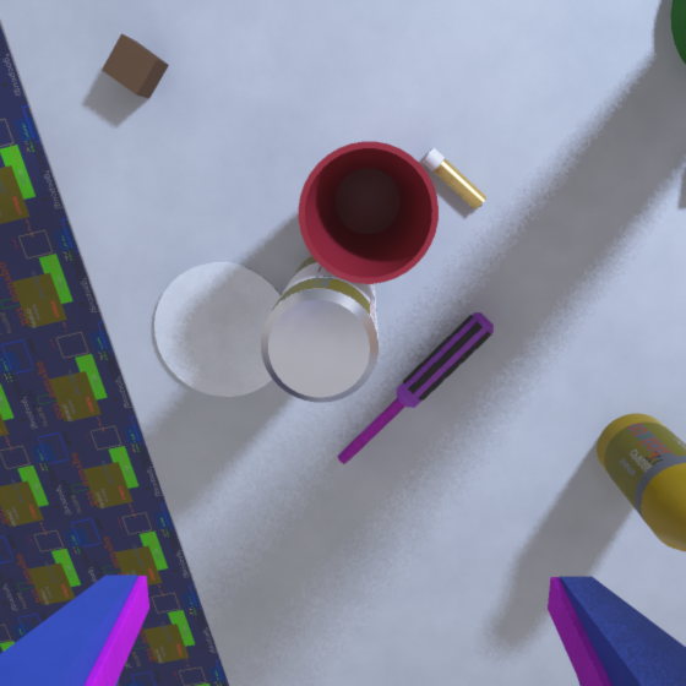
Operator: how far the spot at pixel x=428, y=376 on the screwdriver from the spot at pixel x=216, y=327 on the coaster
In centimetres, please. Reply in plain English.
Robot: Estimated: 14 cm.
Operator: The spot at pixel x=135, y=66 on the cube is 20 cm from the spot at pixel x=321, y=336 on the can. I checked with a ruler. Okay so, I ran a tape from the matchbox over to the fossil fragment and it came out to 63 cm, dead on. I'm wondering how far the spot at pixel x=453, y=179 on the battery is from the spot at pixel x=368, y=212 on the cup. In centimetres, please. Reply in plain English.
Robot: It comes to 5.5 cm.
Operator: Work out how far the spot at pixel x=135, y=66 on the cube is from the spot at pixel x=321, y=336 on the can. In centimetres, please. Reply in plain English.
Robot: I get 20 cm.
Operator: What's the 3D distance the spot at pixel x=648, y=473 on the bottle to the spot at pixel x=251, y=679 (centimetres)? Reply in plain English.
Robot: 33.5 cm
